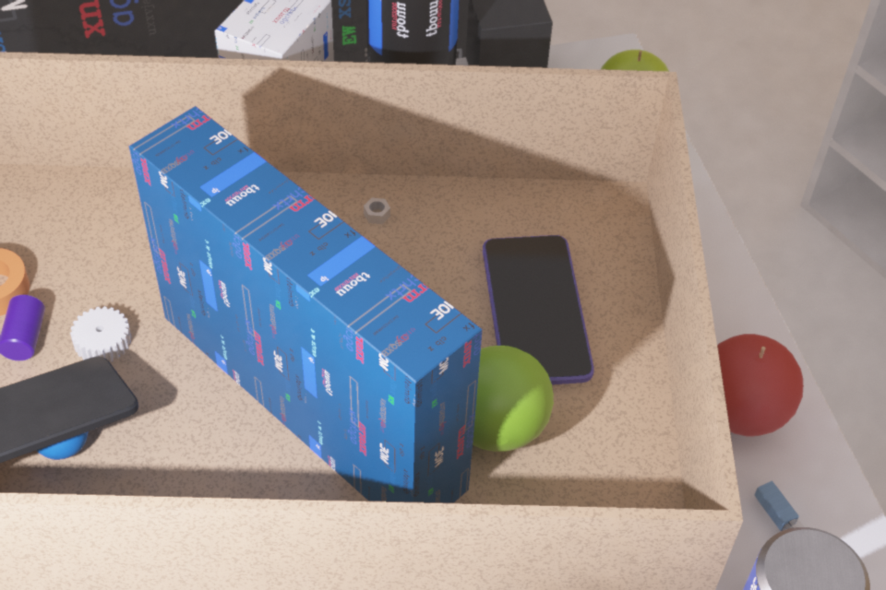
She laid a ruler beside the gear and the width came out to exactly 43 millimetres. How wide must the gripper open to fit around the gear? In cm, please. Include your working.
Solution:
Physical size = 4.3 cm (your figure)
Answer: 4.3 cm
